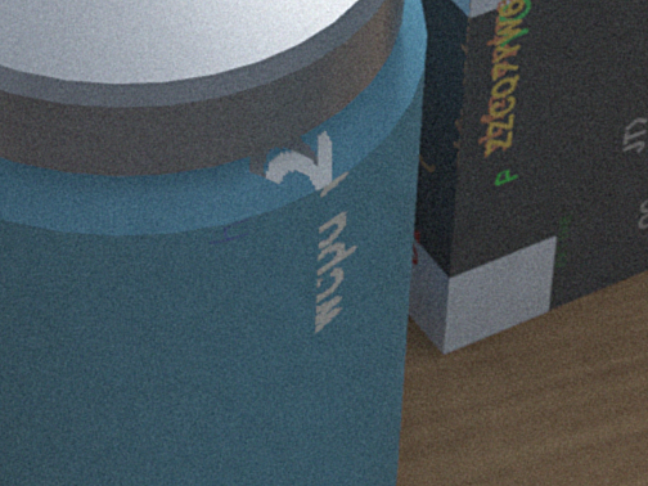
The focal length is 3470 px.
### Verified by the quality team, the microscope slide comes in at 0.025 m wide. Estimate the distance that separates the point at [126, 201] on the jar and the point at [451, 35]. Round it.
Around 0.09 m.

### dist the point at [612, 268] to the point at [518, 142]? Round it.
Around 0.04 m.

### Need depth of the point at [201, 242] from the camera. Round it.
Around 0.42 m.

